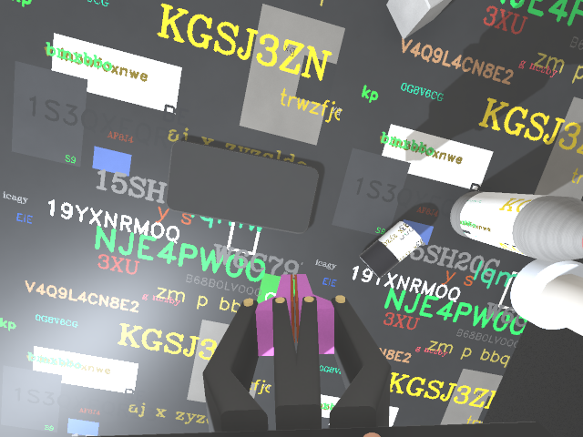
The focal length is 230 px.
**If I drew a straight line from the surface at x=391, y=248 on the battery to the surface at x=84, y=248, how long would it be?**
344 mm

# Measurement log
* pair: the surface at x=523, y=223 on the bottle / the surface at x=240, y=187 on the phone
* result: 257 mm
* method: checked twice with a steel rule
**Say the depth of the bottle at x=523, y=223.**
188 mm

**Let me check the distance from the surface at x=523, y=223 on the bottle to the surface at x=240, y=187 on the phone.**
257 mm

